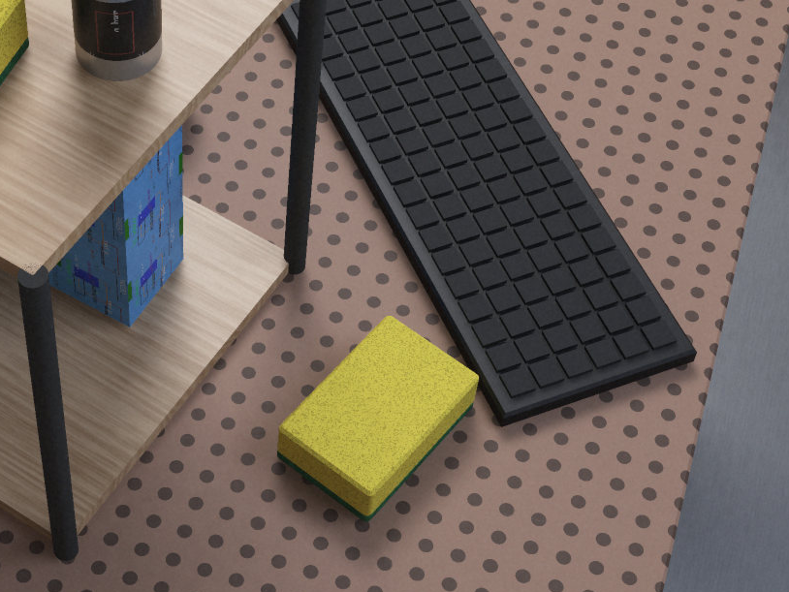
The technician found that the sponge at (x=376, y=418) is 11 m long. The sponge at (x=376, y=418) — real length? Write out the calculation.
11 m can't be right, so I'll go by the picture.
Depth ≈ 108.3 cm
Edges: (314, 484), (437, 348)
Apparent span = √((437 - 314)² + (484 - 348)²) = 183 px
Focal length ≈ 1870 px
Physical span = depth · apparent span / focal length = 108.3 · 183 / 1870 = 10.6 cm
